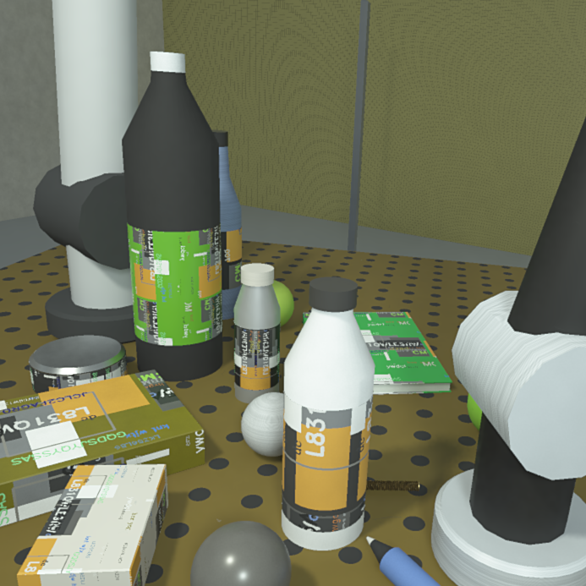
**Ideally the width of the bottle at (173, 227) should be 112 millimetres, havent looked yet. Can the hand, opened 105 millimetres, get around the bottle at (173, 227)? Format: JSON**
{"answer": true}

